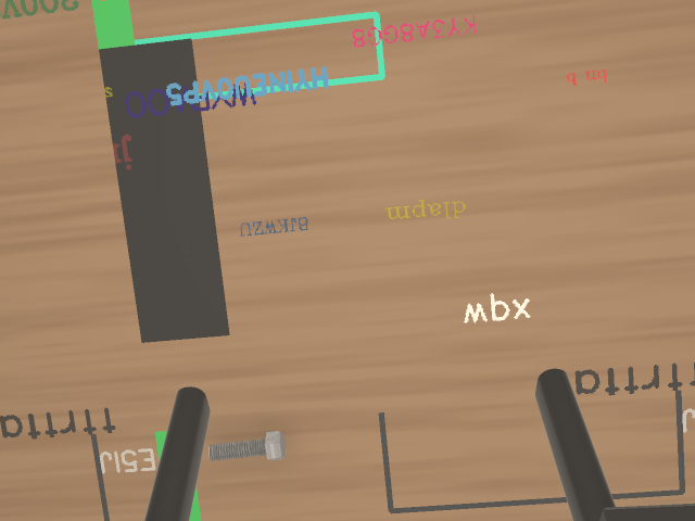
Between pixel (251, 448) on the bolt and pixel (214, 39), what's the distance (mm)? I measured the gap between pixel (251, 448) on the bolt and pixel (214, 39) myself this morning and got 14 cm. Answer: 140
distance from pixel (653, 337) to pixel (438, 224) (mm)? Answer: 82
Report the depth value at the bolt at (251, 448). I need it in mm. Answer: 235
